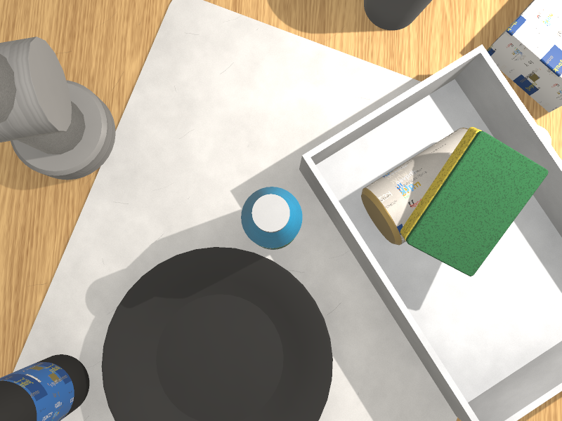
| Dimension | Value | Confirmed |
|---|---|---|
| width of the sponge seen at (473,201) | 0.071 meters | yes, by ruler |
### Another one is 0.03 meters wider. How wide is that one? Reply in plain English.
Going by the figure you gave, it's 0.101 meters.

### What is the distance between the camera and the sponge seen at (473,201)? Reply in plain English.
Depth: 0.41 meters.

